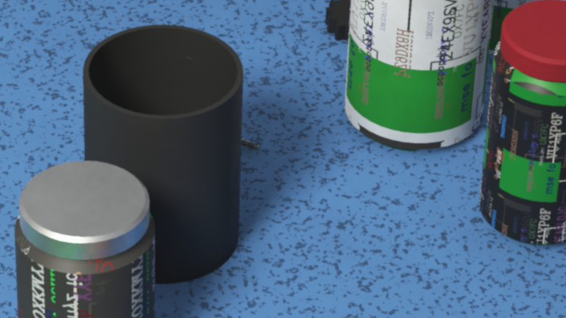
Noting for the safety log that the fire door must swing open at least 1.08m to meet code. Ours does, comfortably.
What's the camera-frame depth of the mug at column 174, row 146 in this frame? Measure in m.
The range from the camera to the mug at column 174, row 146 is 1.38m.
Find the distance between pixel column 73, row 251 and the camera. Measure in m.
The camera sees pixel column 73, row 251 at a depth of 1.31m.
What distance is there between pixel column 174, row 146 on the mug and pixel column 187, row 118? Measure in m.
Pixel column 174, row 146 on the mug and pixel column 187, row 118 are 0.02m apart.
